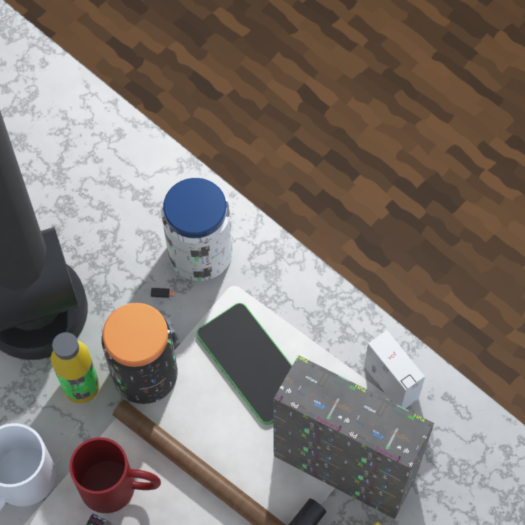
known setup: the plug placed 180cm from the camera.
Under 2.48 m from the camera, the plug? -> Yep.
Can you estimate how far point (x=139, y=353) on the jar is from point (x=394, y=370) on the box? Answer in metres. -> 0.3
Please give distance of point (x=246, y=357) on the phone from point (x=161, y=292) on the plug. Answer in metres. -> 0.14
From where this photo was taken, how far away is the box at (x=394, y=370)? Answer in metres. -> 1.68
